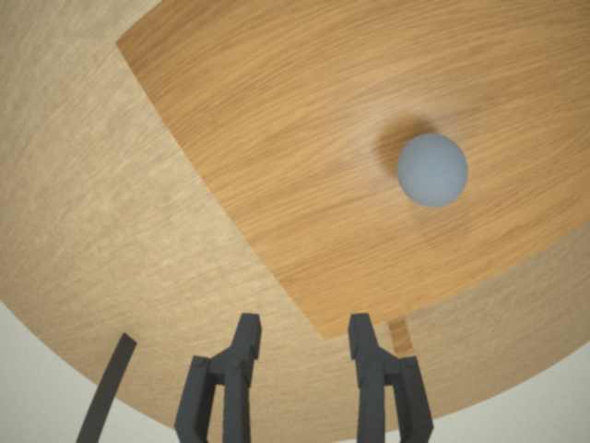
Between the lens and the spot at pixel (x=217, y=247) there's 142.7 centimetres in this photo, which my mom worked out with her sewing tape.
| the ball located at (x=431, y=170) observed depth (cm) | 21 |
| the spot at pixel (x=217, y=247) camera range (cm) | 142.7 |
